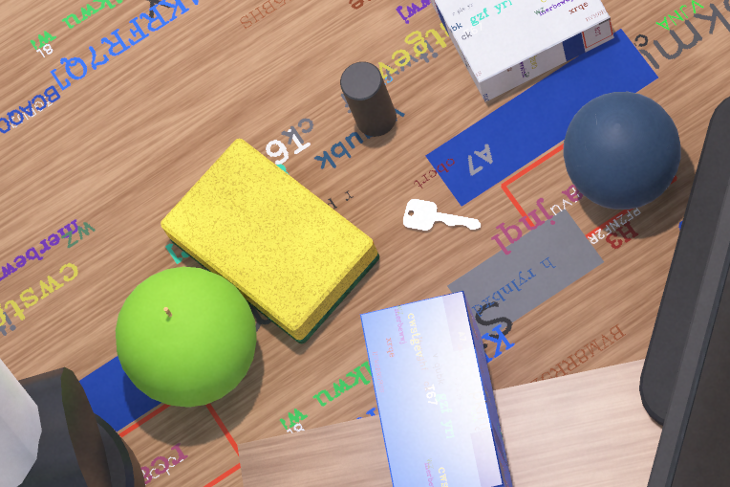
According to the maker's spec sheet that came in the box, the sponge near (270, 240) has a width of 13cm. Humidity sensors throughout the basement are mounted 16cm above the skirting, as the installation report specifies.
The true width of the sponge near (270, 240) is 13cm.
